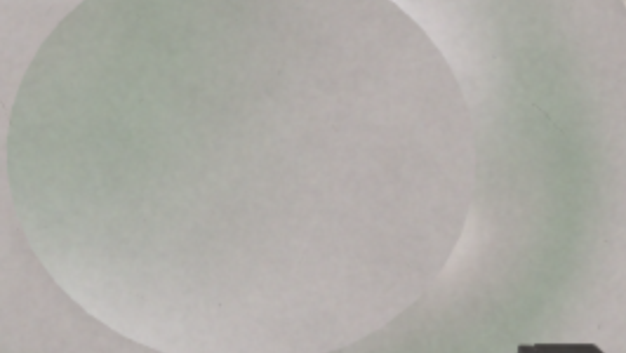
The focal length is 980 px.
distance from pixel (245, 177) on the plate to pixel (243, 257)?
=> 21 mm
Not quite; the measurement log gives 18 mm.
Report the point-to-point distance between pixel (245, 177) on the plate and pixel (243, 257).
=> 18 mm
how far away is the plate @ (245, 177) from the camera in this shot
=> 209 mm
